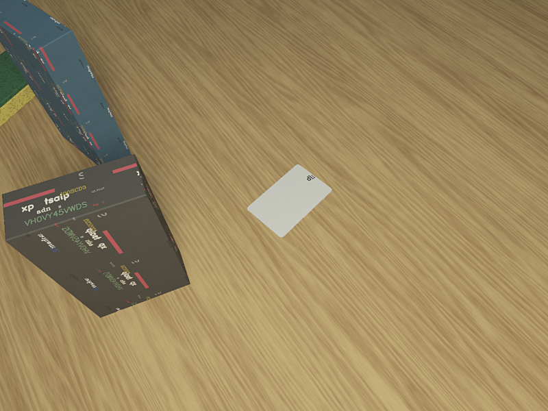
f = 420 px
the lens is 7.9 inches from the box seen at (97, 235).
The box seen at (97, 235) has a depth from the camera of 7.9 inches.
